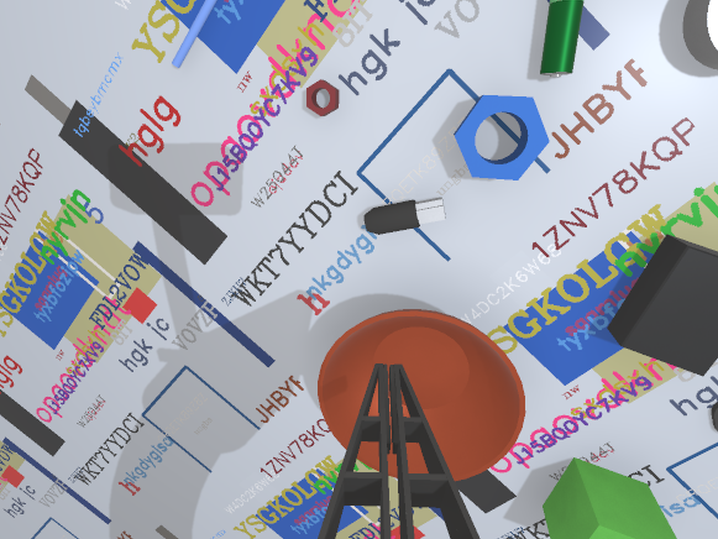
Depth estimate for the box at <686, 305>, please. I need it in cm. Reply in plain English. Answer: Close to 20.6 centimetres.
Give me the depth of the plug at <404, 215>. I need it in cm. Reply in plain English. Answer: It's 22.6 centimetres away.
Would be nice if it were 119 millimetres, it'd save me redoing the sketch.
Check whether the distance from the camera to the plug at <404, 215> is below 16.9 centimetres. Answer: no
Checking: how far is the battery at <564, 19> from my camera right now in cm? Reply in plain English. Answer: I'd estimate 18 centimetres.
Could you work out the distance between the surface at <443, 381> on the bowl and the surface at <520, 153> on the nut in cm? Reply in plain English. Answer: Close to 15 centimetres.
